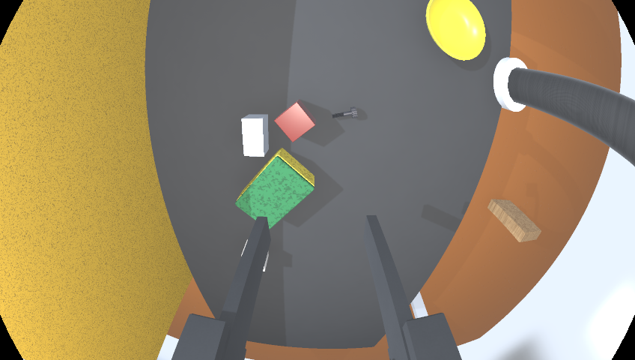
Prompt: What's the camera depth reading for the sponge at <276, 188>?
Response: 27 cm.

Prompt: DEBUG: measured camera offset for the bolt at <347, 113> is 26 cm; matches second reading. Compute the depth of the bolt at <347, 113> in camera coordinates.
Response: 26 cm.

